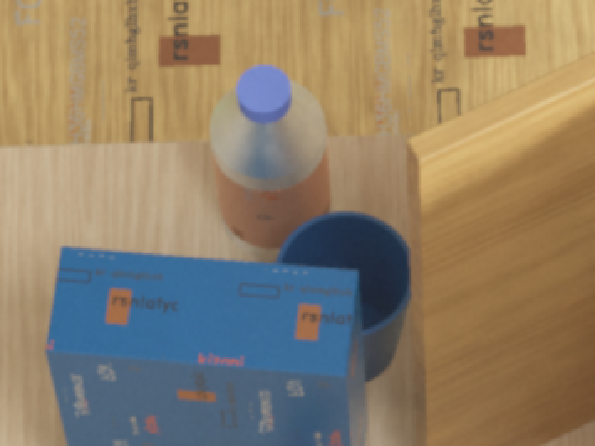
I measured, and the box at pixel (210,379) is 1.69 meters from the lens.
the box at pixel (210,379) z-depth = 1.69 meters
